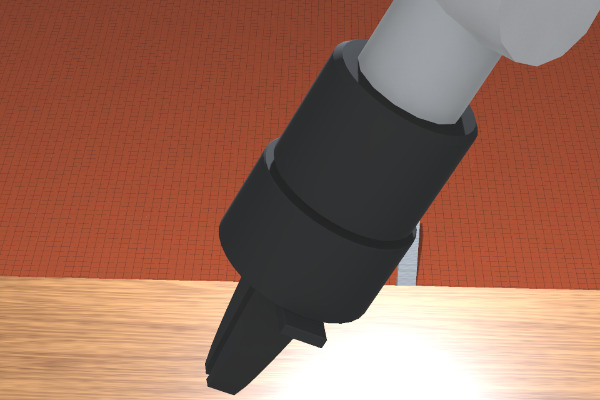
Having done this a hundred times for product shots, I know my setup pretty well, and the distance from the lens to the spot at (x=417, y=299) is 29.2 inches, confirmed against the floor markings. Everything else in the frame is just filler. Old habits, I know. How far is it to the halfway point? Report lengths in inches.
14.6 inches
